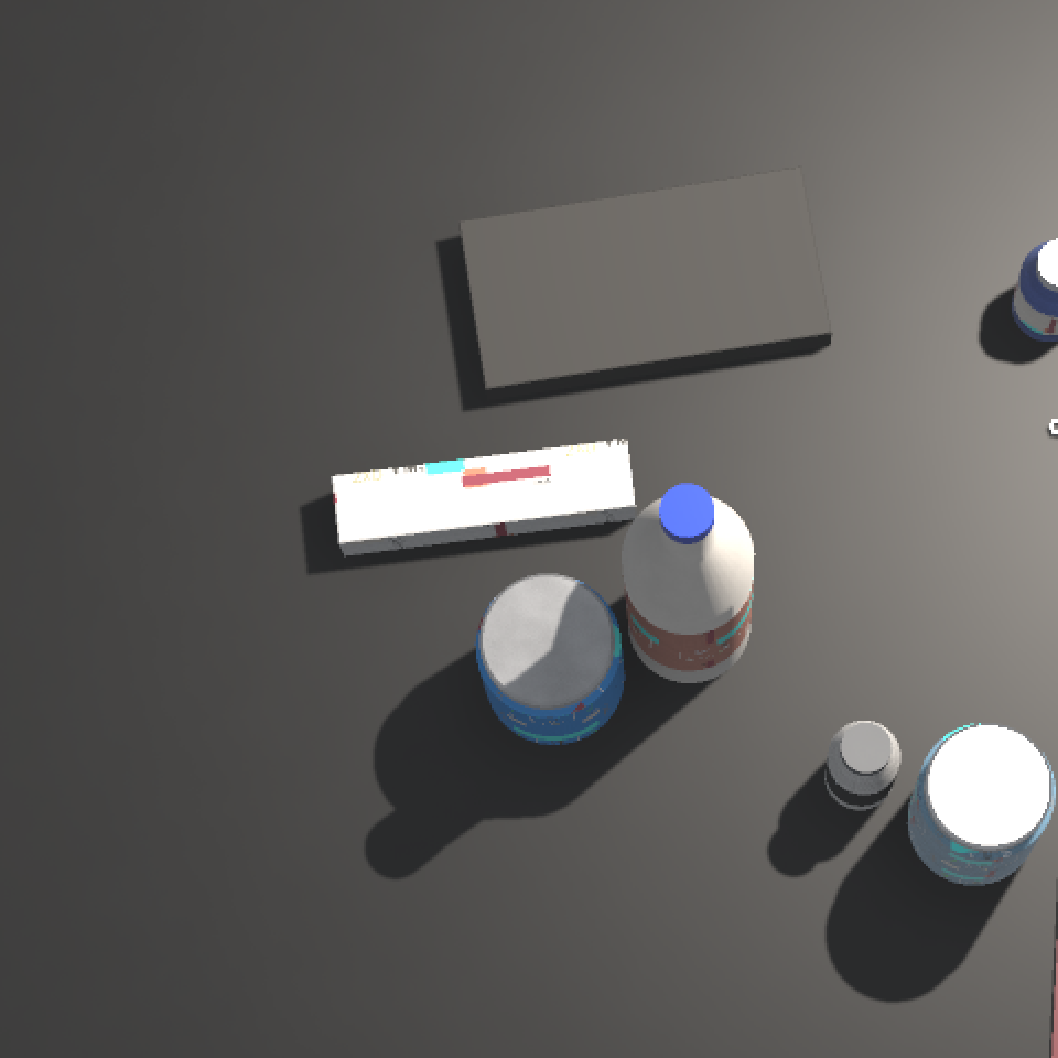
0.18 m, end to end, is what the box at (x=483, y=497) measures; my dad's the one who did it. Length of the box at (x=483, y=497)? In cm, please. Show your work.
Real size ≈ 18.0 cm (as stated)
There's nothing to calculate: the length is 18.0 cm.
